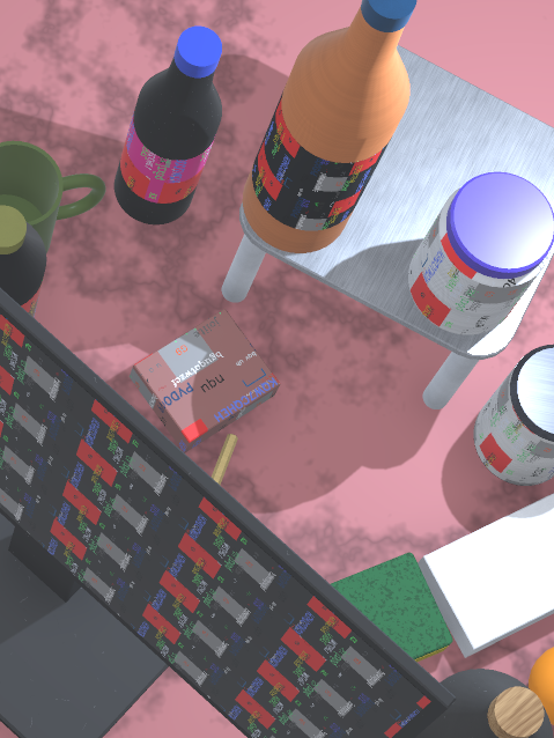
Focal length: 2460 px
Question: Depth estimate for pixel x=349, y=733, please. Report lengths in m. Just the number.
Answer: 1.46

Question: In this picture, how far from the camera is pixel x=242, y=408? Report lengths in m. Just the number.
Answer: 1.78

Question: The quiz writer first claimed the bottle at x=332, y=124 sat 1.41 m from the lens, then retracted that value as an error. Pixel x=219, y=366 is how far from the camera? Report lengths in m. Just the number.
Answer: 1.78

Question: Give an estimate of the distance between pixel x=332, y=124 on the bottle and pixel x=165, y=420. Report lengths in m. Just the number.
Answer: 0.33

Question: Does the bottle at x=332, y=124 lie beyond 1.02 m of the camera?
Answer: yes

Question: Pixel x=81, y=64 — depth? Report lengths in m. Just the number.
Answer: 1.87

